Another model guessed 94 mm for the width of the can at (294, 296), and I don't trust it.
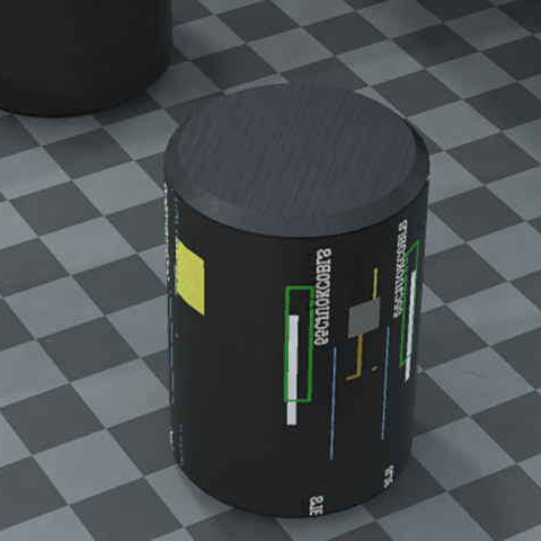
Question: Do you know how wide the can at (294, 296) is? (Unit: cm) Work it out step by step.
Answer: Distance ≈ 62.6 cm
Endpoints: (167, 300), (420, 300)
Span in pixels = 420 − 167 = 253 px
Focal length ≈ 2200 px
Actual span = distance × span in pixels ÷ focal length = 62.6 × 253 ÷ 2200 = 7.2 cm
